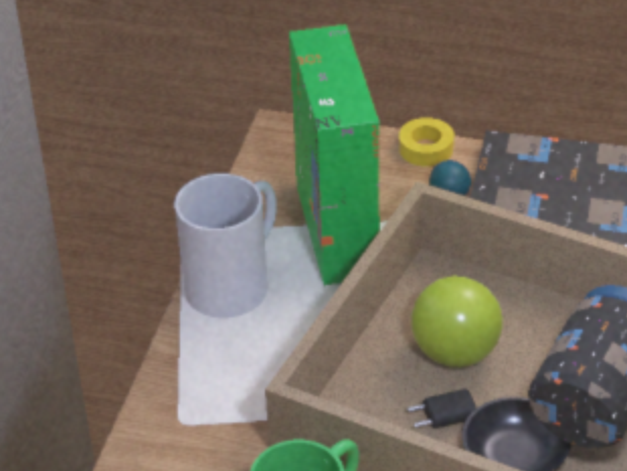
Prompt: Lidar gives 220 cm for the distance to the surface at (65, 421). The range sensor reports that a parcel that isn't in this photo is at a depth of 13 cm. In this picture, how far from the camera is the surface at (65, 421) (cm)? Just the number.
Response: 220

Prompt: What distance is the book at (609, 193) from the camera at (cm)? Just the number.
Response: 169

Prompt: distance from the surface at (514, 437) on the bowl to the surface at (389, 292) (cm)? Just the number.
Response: 21

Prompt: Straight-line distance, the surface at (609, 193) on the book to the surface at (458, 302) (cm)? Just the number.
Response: 27

